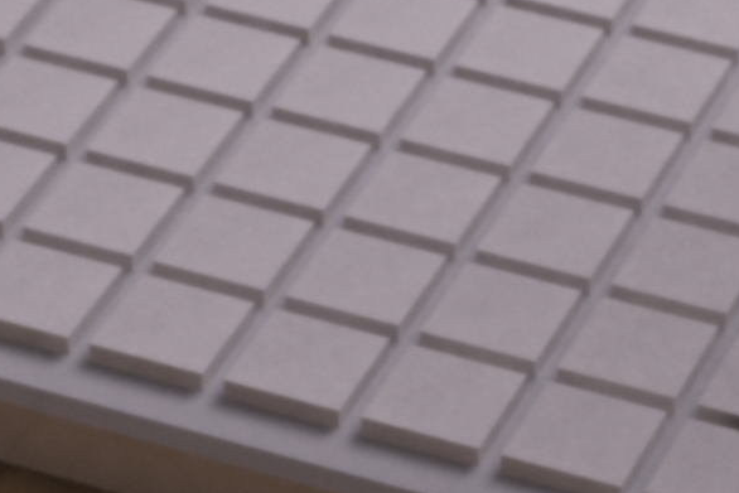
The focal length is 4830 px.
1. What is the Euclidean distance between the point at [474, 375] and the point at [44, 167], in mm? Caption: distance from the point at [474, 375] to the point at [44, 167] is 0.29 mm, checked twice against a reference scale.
Roughly 73 mm. The 0.29 mm figure must have the wrong number or unit.
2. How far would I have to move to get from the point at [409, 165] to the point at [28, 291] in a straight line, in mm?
57 mm
